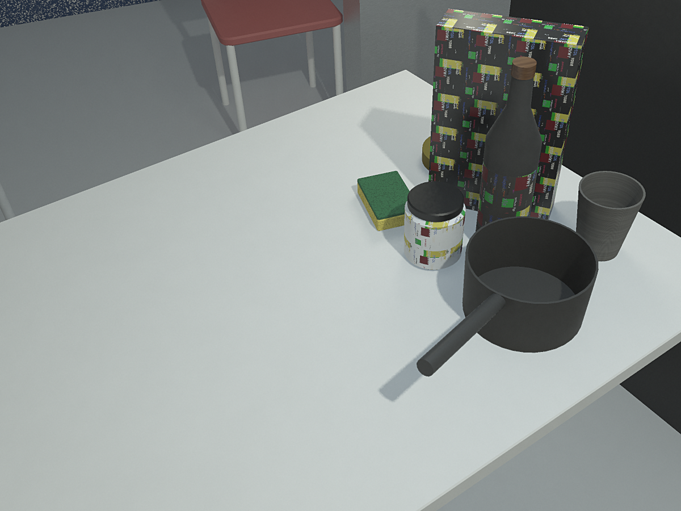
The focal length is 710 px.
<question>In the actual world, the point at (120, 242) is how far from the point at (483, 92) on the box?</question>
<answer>I get 60.9 cm.</answer>
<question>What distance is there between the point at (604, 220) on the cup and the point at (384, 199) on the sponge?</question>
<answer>Just about 33.7 cm.</answer>
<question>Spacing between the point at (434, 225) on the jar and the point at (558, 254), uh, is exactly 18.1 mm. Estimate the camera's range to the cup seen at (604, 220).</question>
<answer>Maybe 99.8 cm.</answer>
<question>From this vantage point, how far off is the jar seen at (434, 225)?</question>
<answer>100.2 cm, roughly.</answer>
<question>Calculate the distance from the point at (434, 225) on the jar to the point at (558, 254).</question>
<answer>I think there's been a mix-up: it looks like 18.1 cm, not 18.1 mm.</answer>
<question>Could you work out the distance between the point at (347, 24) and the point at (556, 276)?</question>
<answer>About 164.9 cm, straight-line.</answer>
